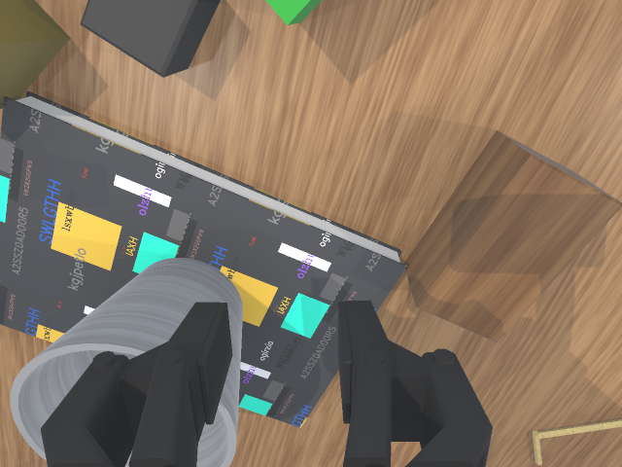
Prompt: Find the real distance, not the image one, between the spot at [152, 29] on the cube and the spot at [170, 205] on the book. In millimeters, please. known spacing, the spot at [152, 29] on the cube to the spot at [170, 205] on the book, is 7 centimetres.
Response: 70mm

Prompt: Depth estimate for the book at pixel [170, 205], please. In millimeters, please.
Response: ~178mm

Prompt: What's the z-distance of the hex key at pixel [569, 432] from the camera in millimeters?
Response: ~245mm

